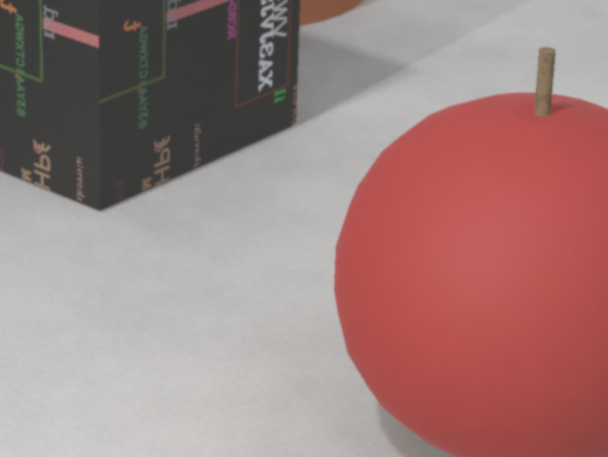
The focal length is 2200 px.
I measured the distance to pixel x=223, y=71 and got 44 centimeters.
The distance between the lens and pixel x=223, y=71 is 44 centimeters.
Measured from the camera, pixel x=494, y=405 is 31.9 centimeters away.
